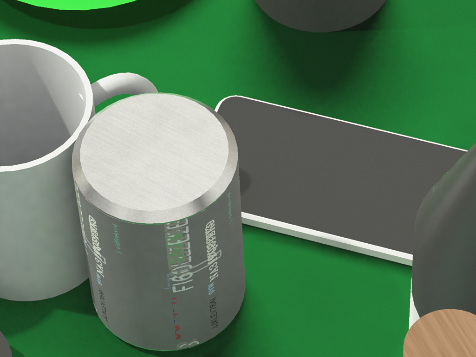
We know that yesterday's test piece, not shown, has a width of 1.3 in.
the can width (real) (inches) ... 3
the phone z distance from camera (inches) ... 43
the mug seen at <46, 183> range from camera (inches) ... 39
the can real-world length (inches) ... 5
